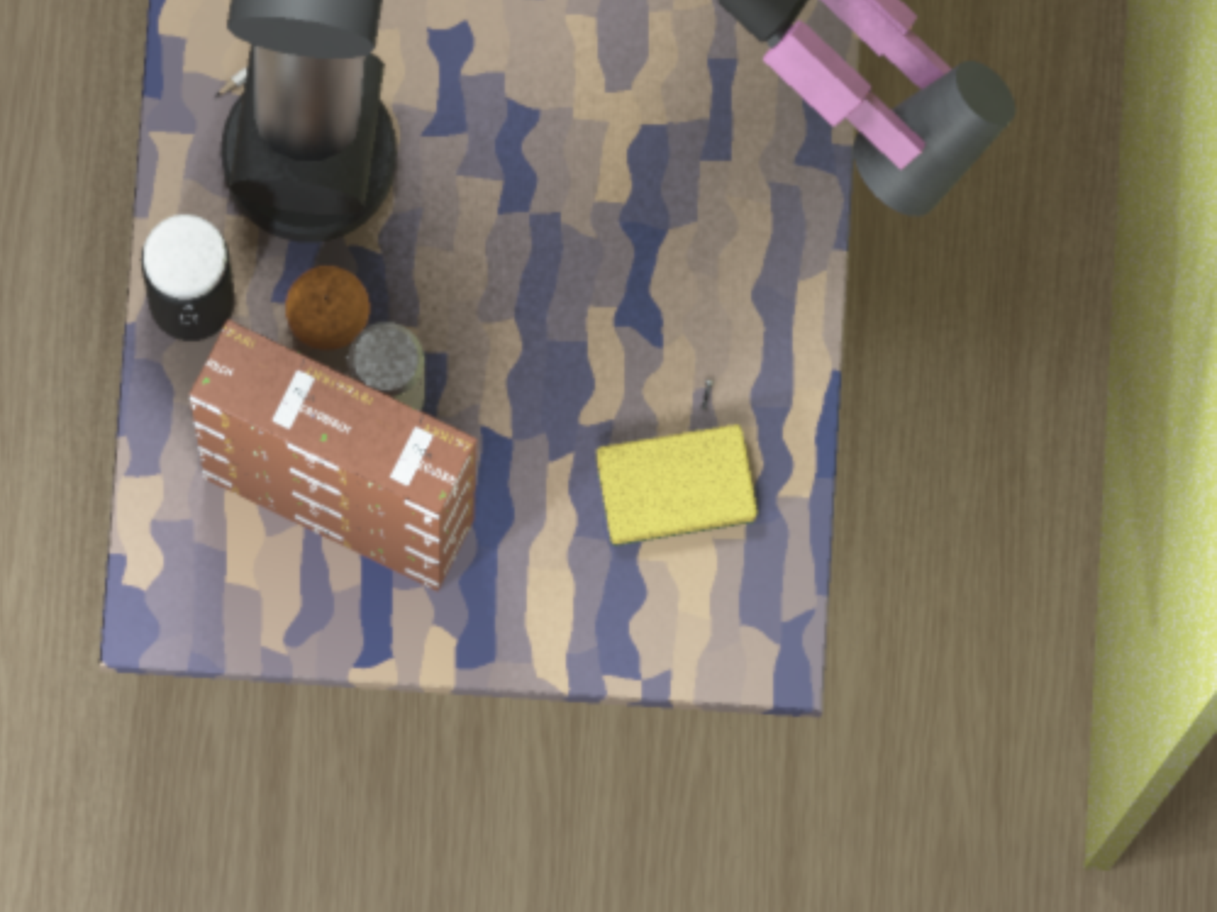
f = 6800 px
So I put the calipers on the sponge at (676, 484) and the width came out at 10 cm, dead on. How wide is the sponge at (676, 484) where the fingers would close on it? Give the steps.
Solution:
Actual size = 10.0 cm (given)
So the width is 10.0 cm.
